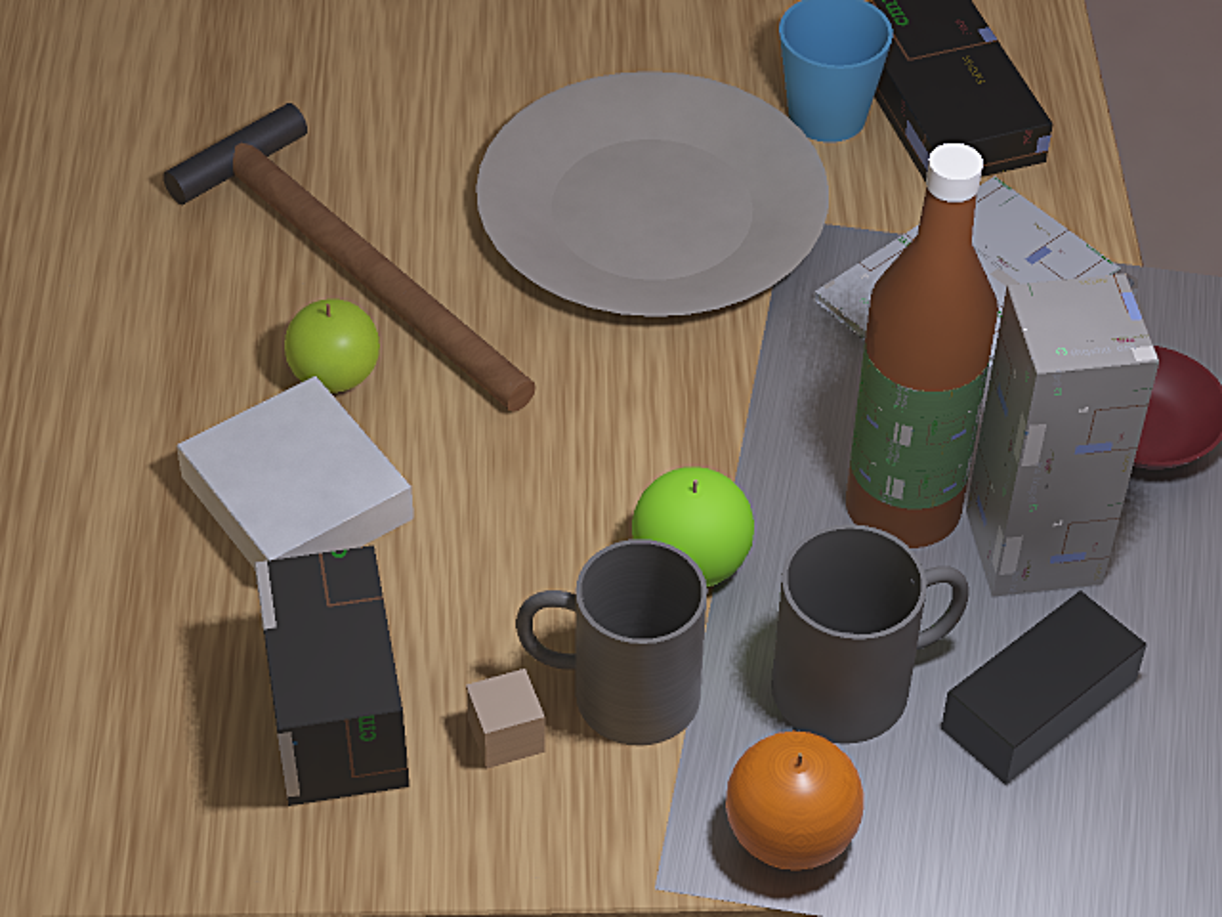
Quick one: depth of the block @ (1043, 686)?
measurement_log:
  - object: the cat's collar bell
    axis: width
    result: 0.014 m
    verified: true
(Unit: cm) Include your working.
Real size ~ 6.3 cm
Edge pixels: (1010, 644), (1076, 726)
Size in pixels = sqrt((1076 - 1010)**2 + (726 - 644)**2) = 105 px
Focal length ~ 2580 px
Depth = focal length * real size / size in pixels = 2580 * 6.3 / 105 = 154.8 cm
